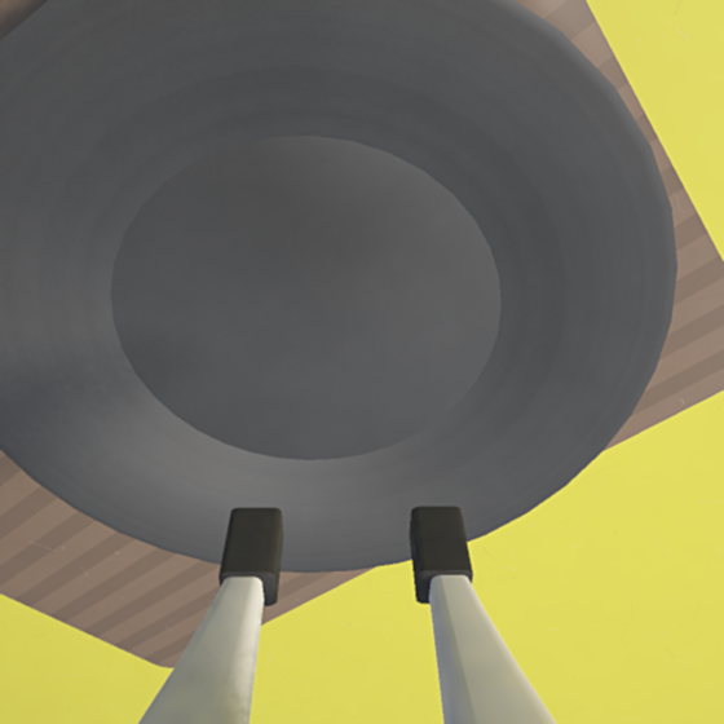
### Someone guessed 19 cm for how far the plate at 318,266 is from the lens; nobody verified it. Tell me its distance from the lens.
20.1 cm

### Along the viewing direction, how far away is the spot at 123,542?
28.9 cm

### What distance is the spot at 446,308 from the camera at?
21.3 cm

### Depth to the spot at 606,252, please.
18.8 cm

